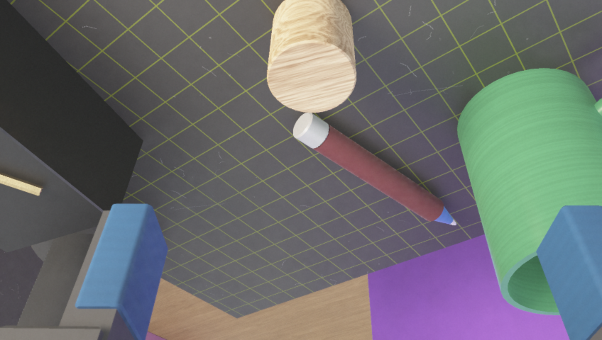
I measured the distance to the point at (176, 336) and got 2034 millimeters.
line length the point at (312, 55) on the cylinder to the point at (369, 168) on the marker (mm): 108
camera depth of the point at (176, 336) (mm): 2034
